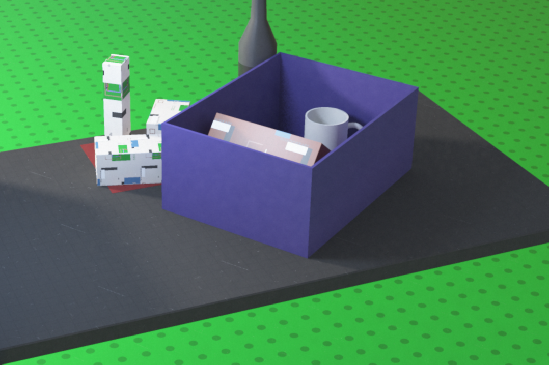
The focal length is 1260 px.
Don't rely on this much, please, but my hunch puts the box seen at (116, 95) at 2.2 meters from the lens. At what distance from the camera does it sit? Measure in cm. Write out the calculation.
Physical size ≈ 15.4 cm
Endpoints: (115, 55), (117, 135)
Size in pixels = √((117 - 115)² + (135 - 55)²) = 80 px
Distance = focal length × physical size / size in pixels = 1260 × 15.4 / 80 = 242.6 cm
